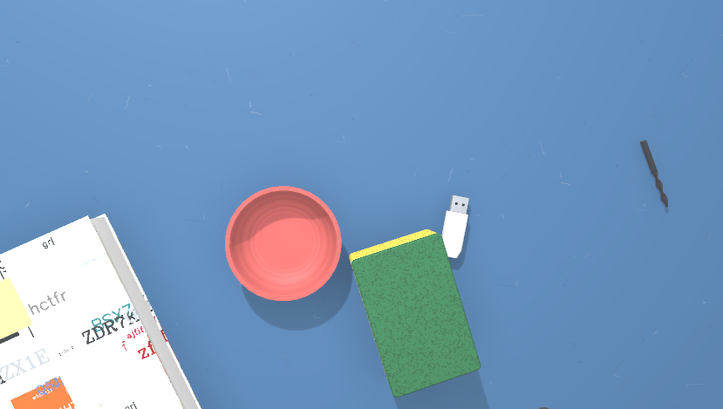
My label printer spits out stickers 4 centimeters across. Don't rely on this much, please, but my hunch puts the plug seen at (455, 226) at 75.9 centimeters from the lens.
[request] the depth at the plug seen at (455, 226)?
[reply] 36.4 centimeters from the camera.
